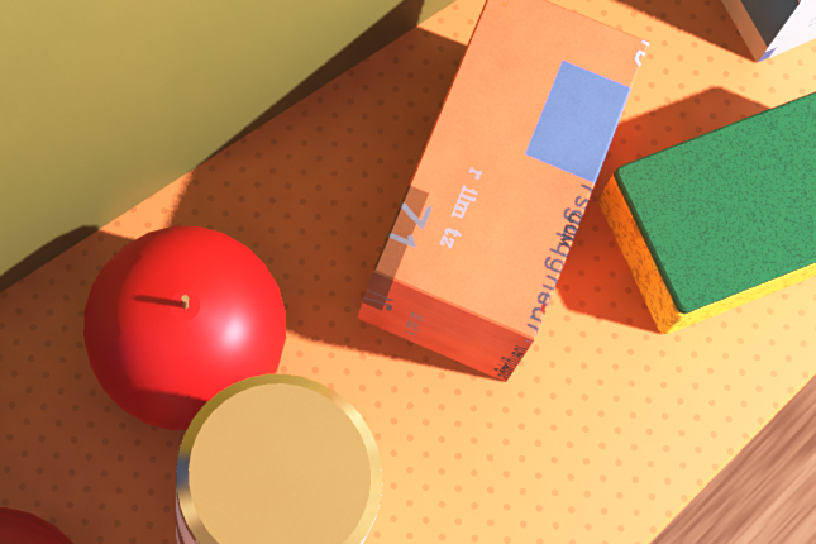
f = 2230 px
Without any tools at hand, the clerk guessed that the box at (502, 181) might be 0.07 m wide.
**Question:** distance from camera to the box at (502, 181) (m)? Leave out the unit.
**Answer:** 0.8

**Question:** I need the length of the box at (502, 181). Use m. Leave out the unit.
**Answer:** 0.14

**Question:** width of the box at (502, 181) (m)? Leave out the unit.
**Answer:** 0.06

